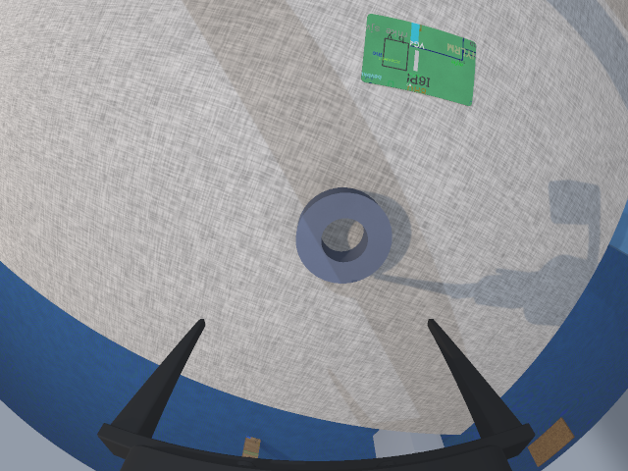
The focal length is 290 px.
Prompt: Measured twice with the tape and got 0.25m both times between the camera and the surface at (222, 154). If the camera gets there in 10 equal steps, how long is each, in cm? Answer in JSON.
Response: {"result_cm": 2.5}

